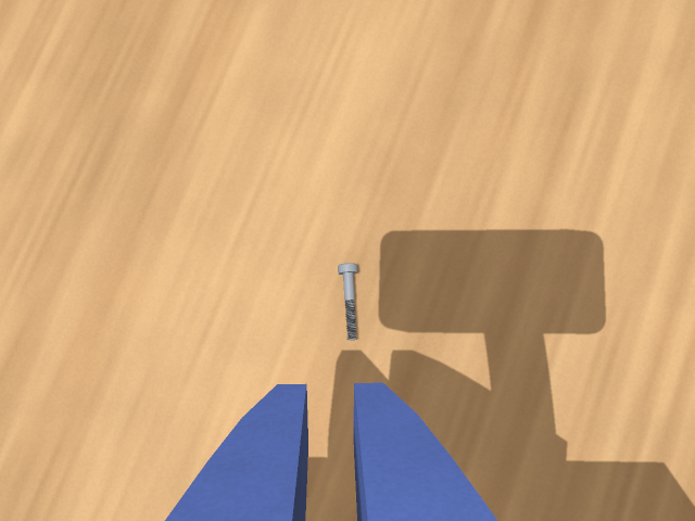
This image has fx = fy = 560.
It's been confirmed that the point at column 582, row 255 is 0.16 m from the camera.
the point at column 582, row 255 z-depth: 0.16 m
